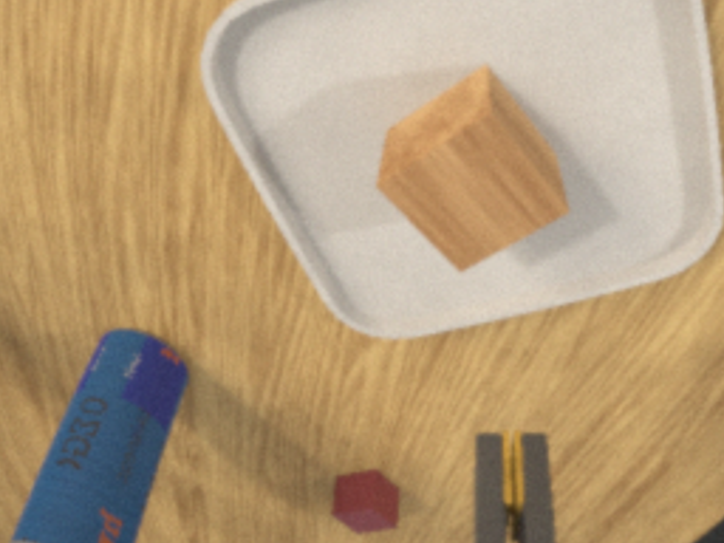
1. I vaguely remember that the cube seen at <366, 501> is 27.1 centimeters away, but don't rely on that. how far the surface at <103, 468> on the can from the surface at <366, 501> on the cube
16.7 centimeters
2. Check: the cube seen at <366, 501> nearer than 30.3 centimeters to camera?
no
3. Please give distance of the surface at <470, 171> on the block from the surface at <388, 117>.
4.6 centimeters
